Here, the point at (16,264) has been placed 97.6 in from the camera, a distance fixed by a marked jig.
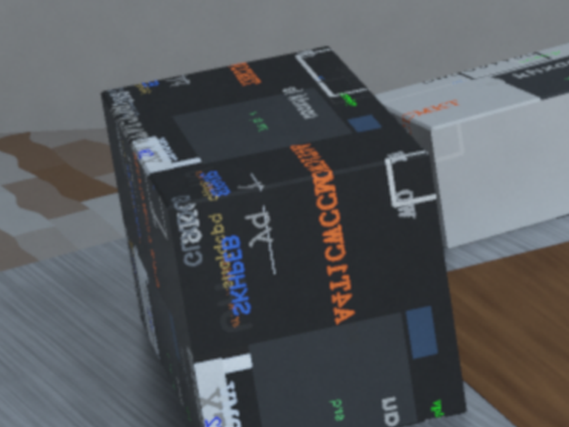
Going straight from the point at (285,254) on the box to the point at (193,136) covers 1.8 in.
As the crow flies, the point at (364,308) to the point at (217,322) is 1.1 in.
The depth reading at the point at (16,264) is 97.6 in.
